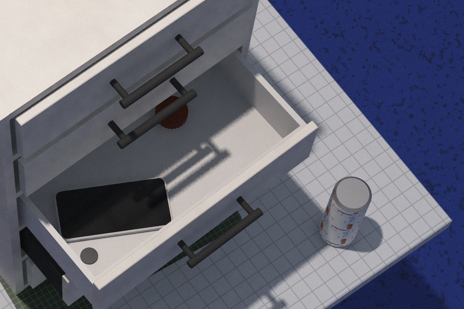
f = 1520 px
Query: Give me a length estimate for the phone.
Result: around 0.14 metres
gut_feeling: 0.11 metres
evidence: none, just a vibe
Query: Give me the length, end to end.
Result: around 0.14 metres
